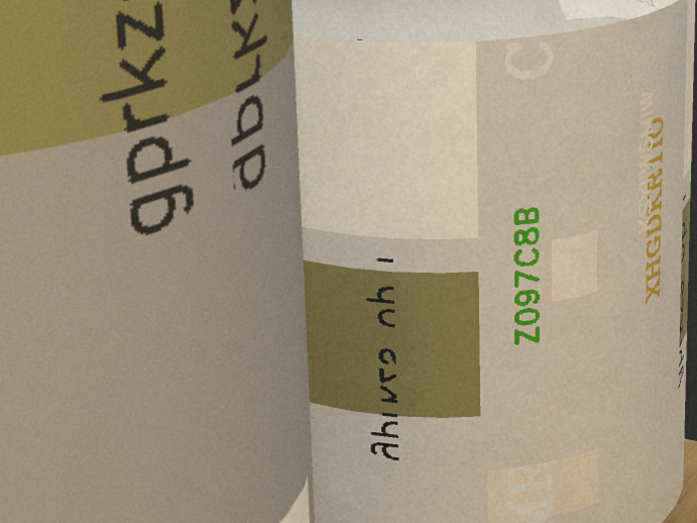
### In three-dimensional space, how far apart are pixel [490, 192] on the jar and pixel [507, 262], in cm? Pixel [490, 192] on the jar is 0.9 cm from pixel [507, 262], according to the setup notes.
0.9 cm

